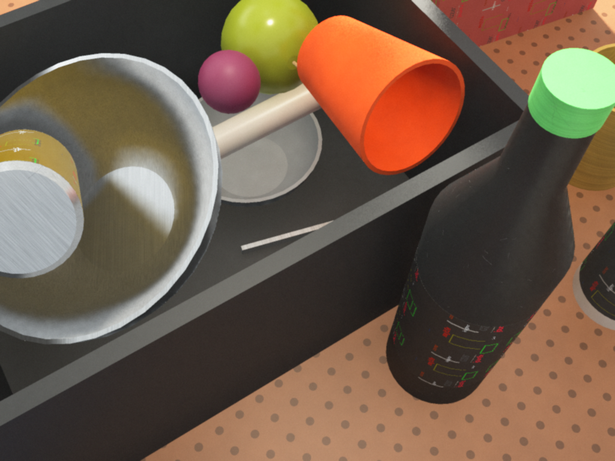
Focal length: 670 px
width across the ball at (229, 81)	41 mm
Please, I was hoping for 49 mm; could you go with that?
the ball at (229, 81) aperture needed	41 mm
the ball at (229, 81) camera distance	440 mm
